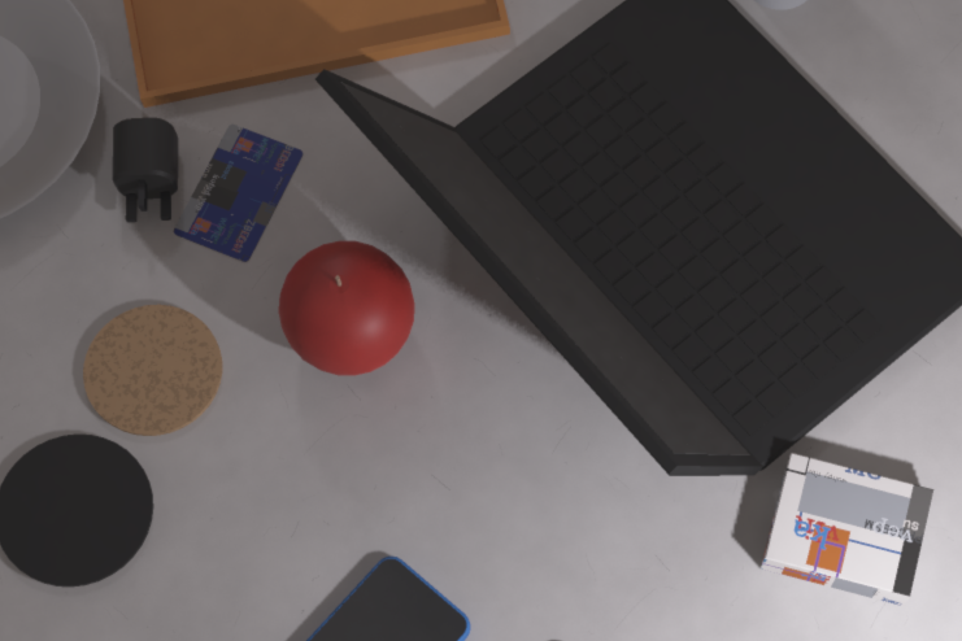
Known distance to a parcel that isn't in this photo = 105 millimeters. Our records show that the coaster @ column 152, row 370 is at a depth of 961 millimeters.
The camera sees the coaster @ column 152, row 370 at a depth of 961 millimeters.
